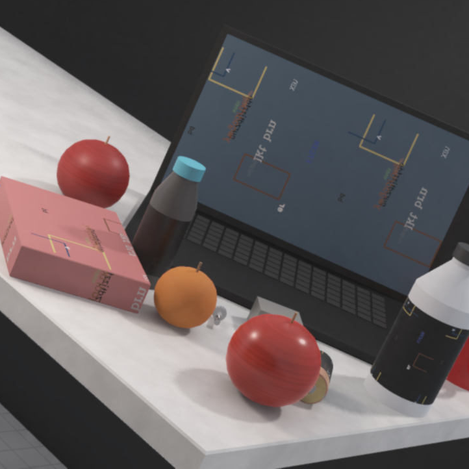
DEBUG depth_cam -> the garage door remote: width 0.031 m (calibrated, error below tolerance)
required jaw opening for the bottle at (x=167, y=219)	0.04 m.
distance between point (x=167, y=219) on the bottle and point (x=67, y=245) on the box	0.11 m.
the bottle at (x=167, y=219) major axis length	0.12 m.
